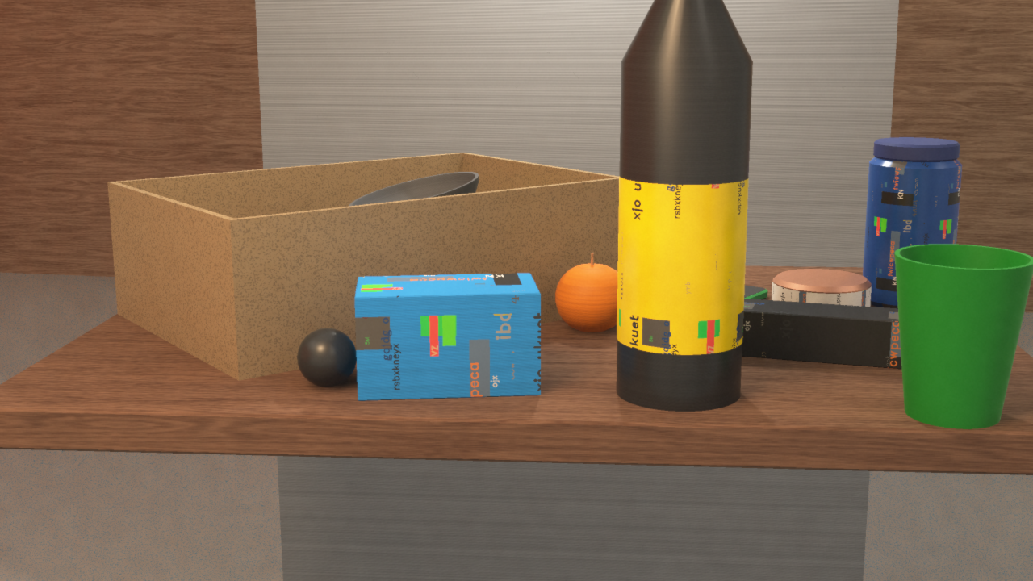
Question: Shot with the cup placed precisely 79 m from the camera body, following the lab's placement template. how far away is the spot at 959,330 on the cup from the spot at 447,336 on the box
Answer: 33.8 cm.

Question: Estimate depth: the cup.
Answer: It looks closer to 79 cm, so I'd double-check that 79 m.

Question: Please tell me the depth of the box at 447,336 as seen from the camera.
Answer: 86.8 cm.

